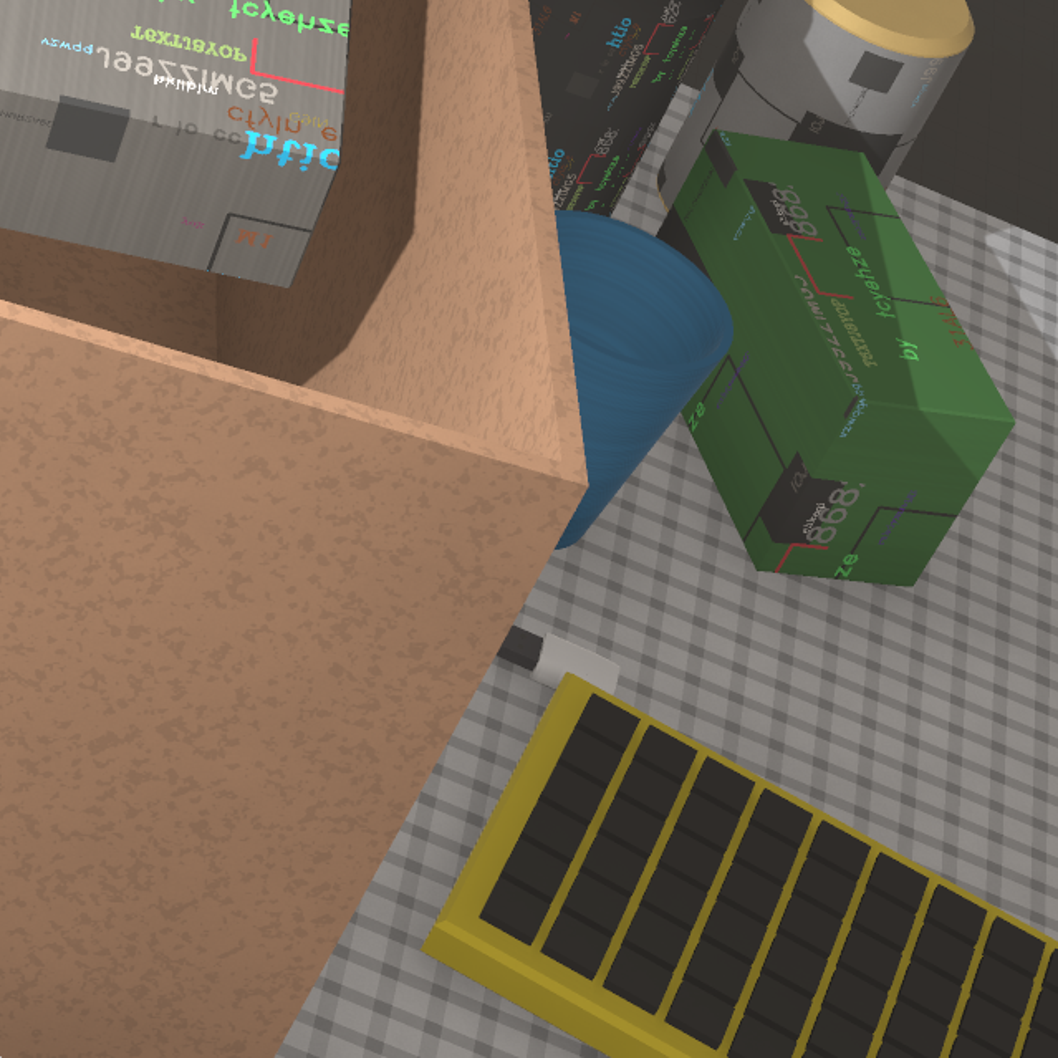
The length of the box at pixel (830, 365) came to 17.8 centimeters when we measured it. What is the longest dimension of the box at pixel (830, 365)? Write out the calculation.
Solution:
Real span ≈ 17.8 cm (from the question)
There's nothing to calculate: the length is 17.8 cm.
